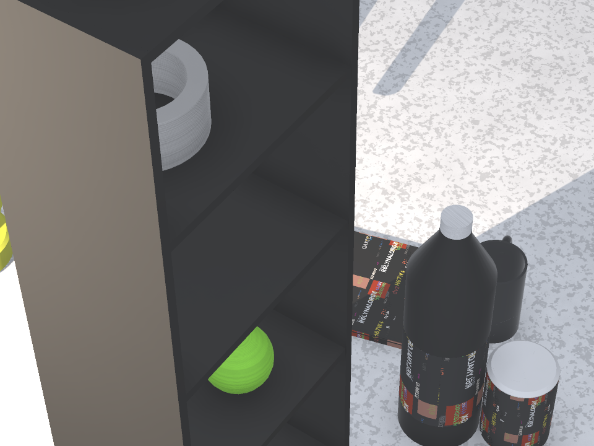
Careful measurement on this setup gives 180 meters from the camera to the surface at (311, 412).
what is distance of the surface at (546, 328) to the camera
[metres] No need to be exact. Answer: Roughly 1.8 meters.
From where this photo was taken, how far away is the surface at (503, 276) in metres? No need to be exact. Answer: Roughly 1.7 meters.
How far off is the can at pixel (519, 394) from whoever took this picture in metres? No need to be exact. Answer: Roughly 1.6 meters.
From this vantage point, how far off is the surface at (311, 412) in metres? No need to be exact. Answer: It looks closer to 1.6 meters, so I'd double-check that 180 meters.
